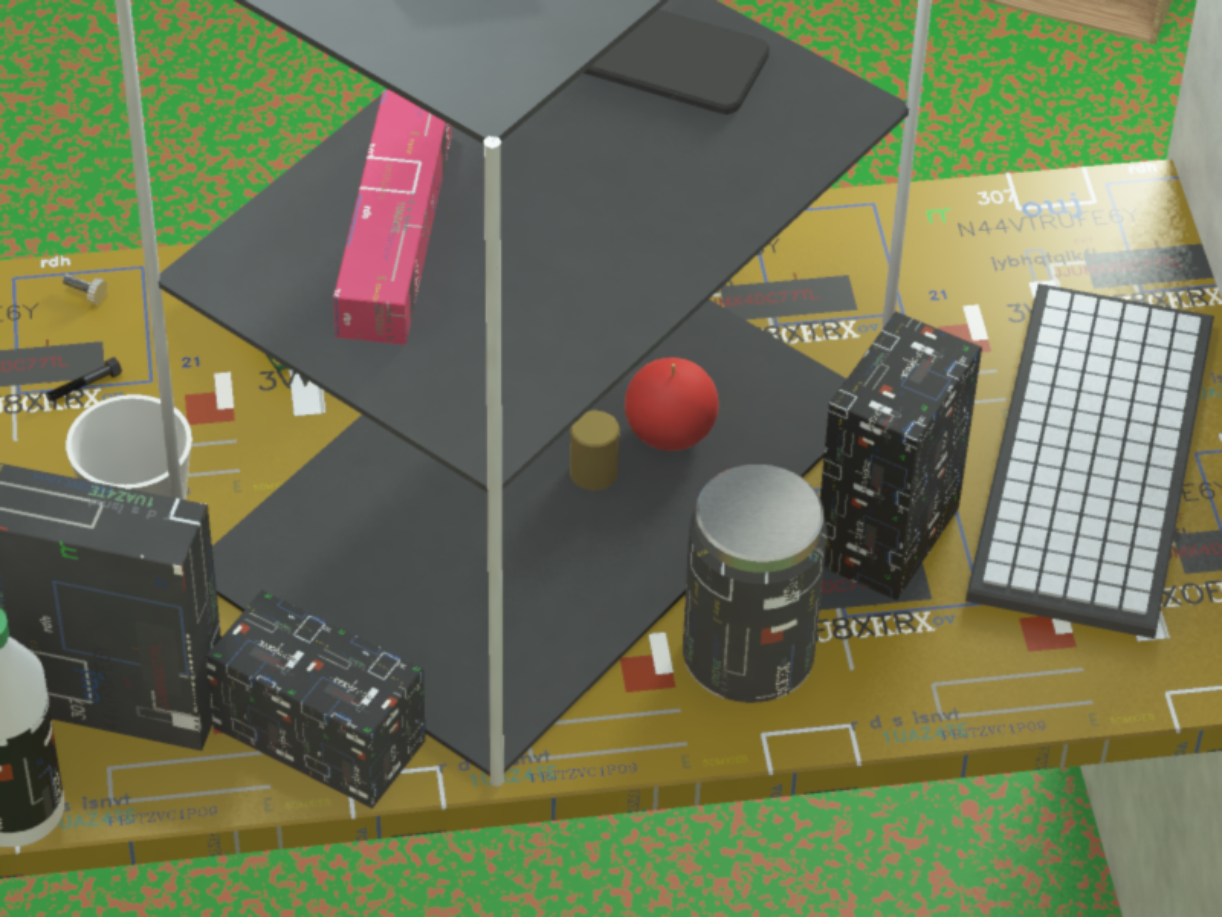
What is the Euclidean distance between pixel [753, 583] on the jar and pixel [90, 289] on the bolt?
0.6 m

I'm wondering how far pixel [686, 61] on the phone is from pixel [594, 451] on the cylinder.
0.28 m

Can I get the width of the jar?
0.09 m

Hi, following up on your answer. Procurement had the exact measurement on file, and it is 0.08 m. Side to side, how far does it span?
0.08 m

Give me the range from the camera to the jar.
2.06 m

